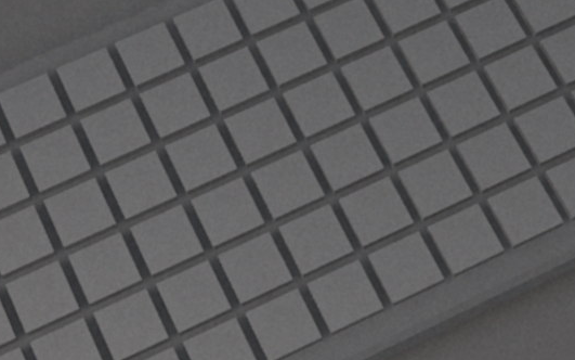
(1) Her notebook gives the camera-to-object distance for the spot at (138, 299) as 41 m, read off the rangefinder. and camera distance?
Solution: About 40.6 centimetres, going by the photo. Is 41 m a typo?
